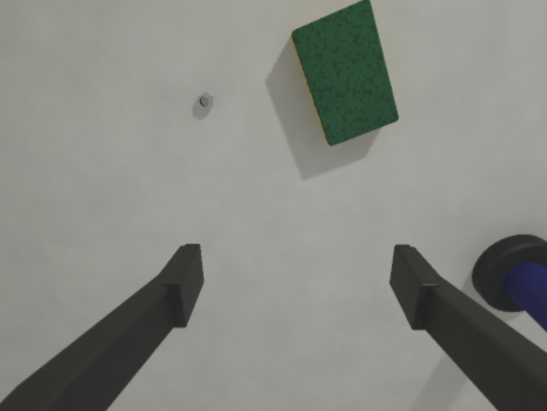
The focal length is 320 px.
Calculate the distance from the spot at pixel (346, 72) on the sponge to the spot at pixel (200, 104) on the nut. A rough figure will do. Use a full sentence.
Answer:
A string stretched from the spot at pixel (346, 72) on the sponge to the spot at pixel (200, 104) on the nut would measure 13 centimetres.
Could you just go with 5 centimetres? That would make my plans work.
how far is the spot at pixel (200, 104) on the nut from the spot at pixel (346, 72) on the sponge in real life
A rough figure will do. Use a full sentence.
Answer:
Taking depth into account, the spot at pixel (346, 72) on the sponge and the spot at pixel (200, 104) on the nut are 13 centimetres apart.
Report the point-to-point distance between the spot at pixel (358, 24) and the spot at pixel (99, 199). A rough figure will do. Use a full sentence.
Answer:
Measured in 3D, the distance from the spot at pixel (358, 24) to the spot at pixel (99, 199) is 29 centimetres.
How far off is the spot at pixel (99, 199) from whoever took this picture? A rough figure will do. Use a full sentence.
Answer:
The spot at pixel (99, 199) has a depth from the camera of 33 centimetres.
